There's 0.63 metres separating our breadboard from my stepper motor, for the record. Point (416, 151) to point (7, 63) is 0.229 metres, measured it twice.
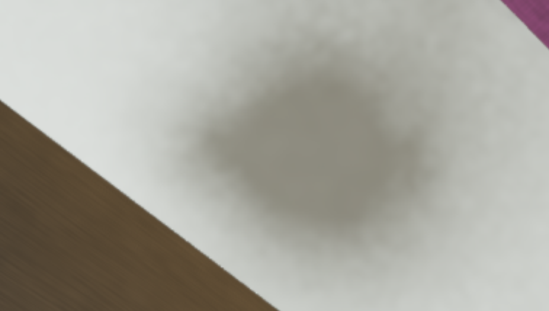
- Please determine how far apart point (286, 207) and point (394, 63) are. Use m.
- roughly 0.107 metres
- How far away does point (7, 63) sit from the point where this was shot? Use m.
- roughly 0.283 metres
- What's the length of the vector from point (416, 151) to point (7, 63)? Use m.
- 0.229 metres
